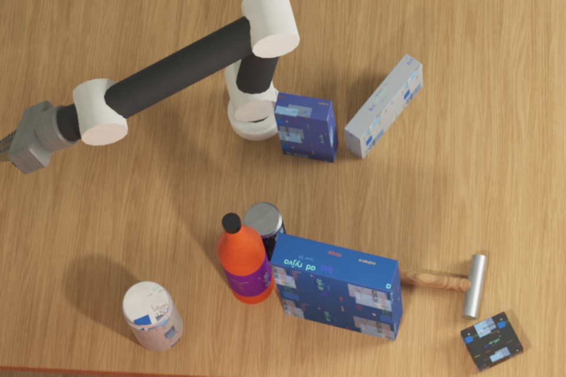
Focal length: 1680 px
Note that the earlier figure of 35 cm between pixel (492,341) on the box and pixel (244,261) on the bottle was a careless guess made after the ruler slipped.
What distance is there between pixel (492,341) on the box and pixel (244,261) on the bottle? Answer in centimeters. 44 cm
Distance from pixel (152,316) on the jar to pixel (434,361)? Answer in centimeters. 48 cm
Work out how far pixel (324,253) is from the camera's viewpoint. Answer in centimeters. 264 cm
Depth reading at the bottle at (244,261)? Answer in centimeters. 271 cm
